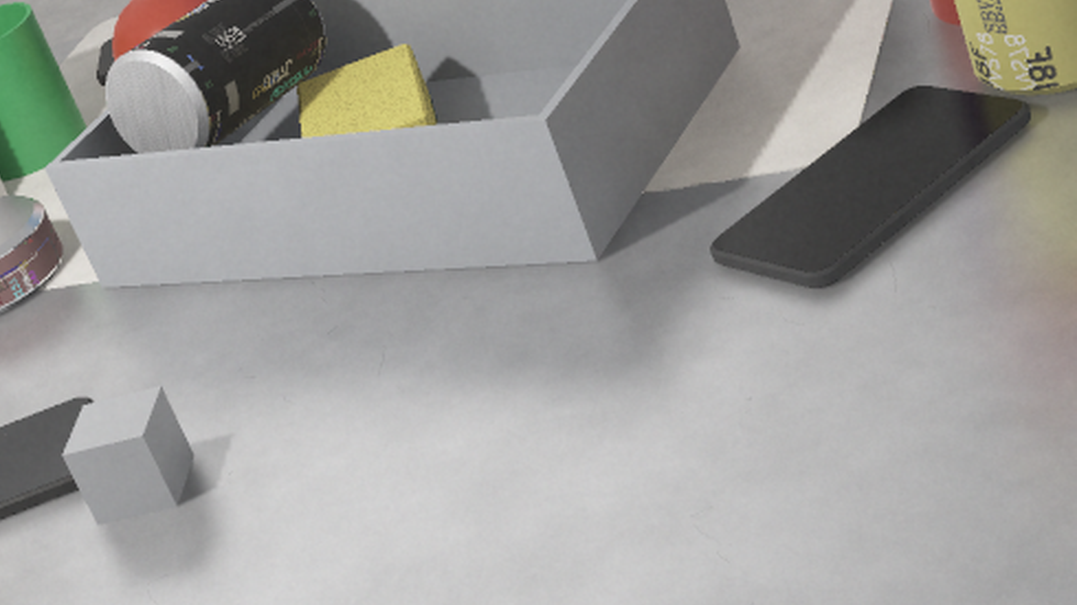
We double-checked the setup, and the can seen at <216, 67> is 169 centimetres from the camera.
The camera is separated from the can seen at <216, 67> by 169 centimetres.
